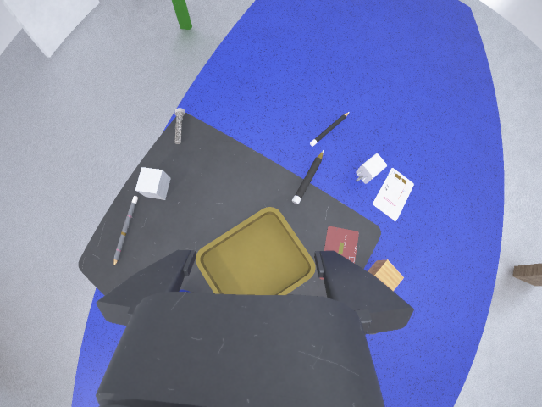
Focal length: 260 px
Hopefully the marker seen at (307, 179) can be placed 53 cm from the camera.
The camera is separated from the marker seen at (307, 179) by 41.2 cm.
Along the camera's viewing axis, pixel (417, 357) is 35.3 cm out.
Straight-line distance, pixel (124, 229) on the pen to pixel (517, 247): 224.3 cm.
